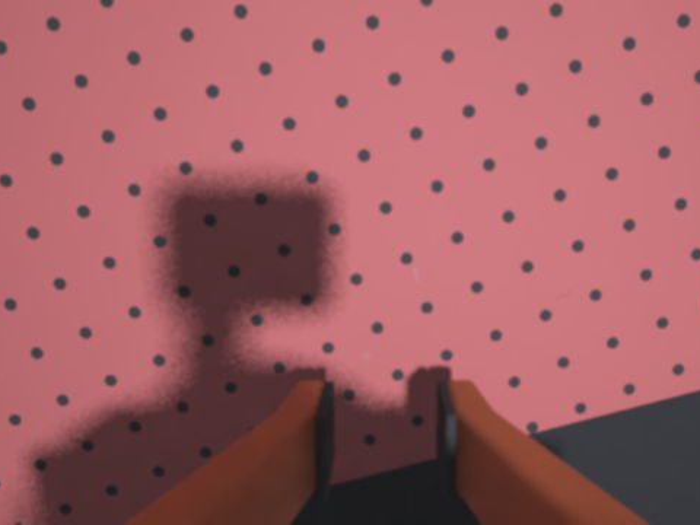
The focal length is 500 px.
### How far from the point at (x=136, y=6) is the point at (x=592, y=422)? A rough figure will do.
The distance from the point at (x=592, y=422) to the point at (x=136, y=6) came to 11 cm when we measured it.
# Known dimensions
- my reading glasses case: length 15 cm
I get 11 cm.

